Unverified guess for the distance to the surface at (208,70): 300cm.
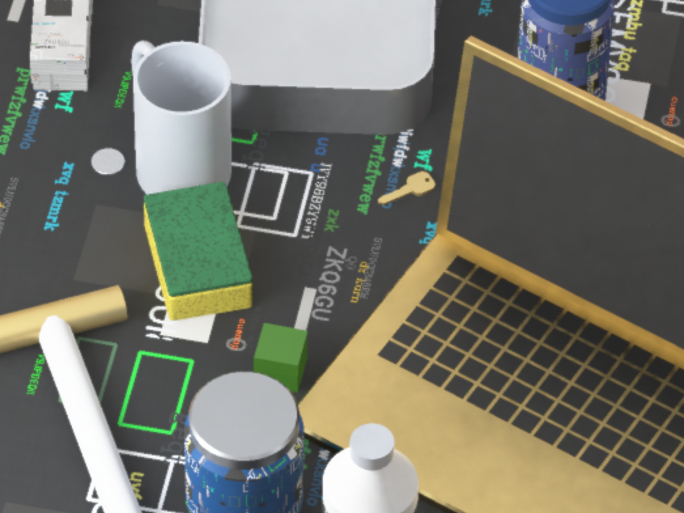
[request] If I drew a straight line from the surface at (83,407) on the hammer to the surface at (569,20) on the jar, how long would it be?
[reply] ~46cm.
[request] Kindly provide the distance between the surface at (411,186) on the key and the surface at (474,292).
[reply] ~12cm.
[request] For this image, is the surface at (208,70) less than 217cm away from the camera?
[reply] No.
